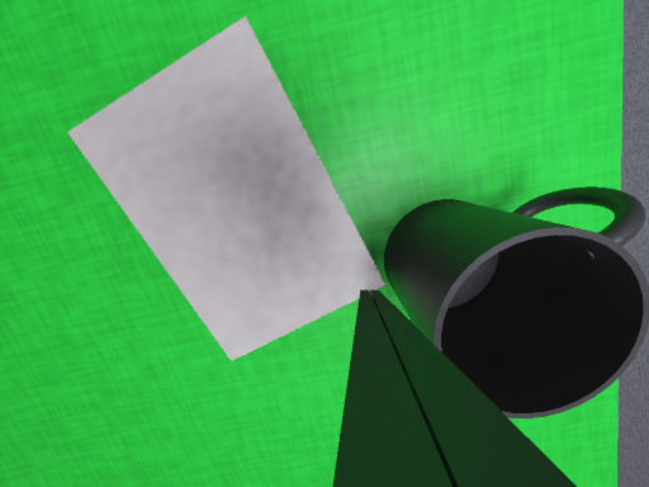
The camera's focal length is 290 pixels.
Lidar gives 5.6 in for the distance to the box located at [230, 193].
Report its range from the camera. The camera is 5.6 in from the box located at [230, 193].
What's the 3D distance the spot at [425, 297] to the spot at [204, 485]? Straight line: 9.8 in.
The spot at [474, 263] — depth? 3.7 in from the camera.
